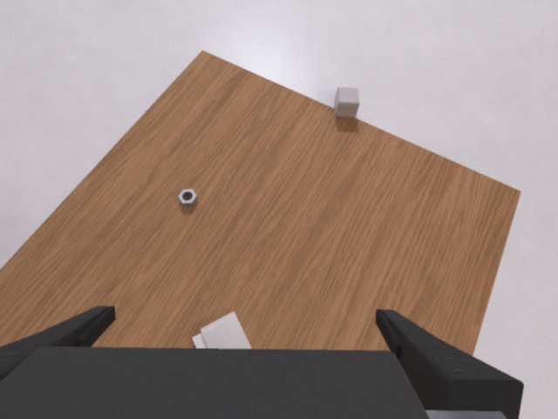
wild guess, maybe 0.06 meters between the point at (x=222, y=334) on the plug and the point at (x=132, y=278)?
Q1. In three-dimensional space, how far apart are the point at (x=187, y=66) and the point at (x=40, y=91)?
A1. 0.14 meters

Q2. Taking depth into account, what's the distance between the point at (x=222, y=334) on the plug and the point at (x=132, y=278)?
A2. 0.08 meters

